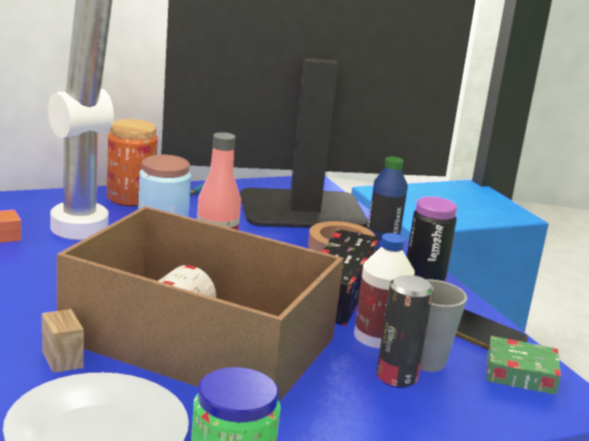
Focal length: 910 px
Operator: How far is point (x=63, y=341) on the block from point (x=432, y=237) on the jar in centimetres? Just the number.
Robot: 56.7
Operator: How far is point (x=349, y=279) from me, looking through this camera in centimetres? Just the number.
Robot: 124.9
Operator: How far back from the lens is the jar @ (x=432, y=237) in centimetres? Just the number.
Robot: 135
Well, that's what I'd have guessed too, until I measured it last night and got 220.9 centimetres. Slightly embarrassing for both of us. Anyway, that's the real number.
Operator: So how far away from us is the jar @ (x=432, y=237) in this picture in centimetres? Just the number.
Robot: 220.9
